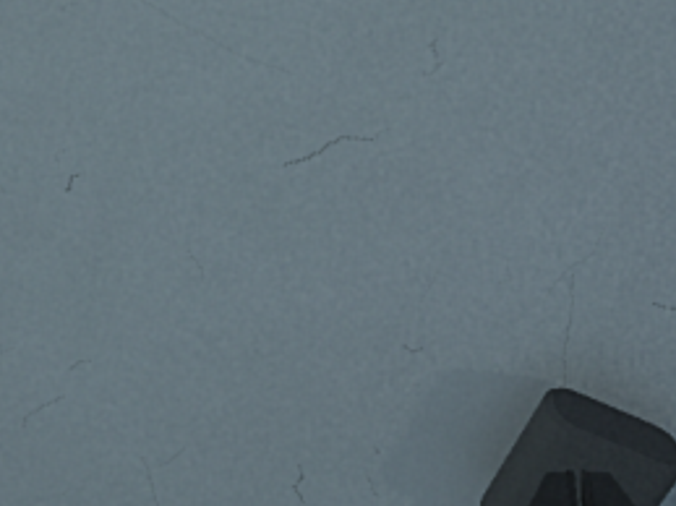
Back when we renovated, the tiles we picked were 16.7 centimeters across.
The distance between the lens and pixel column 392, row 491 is 22.4 centimeters.
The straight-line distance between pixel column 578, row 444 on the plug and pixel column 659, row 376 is 2.9 centimeters.
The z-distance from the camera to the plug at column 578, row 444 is 18.4 centimeters.
